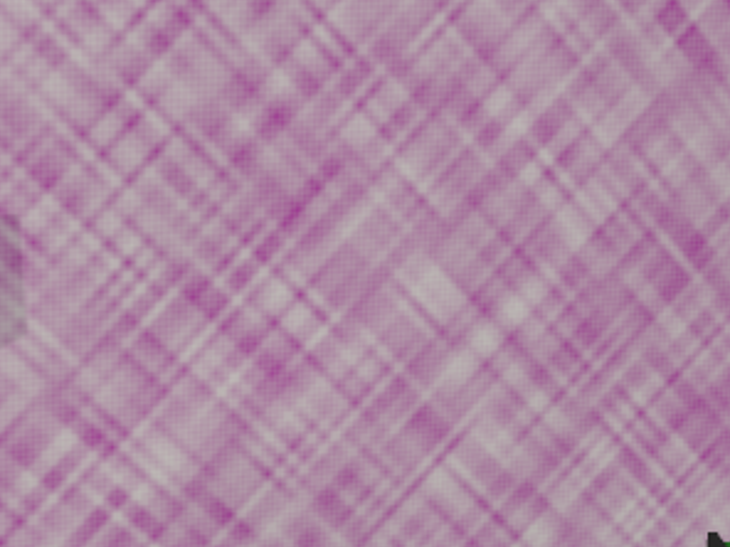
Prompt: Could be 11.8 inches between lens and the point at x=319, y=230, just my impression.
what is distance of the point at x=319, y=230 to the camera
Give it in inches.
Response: 8.9

